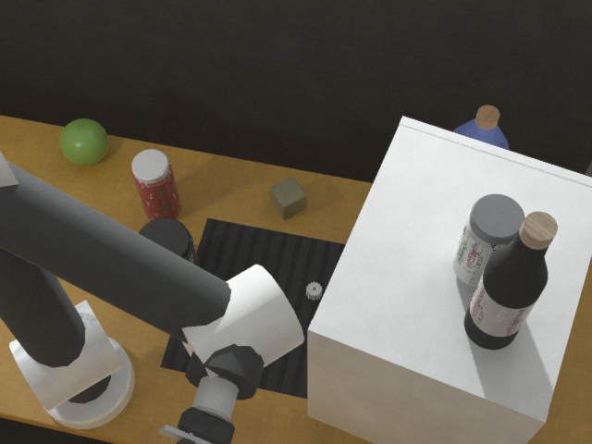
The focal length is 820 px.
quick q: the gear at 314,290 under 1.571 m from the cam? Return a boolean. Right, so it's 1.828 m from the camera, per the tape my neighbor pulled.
false
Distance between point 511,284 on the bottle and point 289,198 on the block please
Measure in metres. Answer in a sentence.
Measured point to point, point 511,284 on the bottle and point 289,198 on the block are 0.87 m apart.
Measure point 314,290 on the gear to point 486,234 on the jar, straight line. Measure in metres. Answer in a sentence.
Point 314,290 on the gear and point 486,234 on the jar are 0.693 m apart.
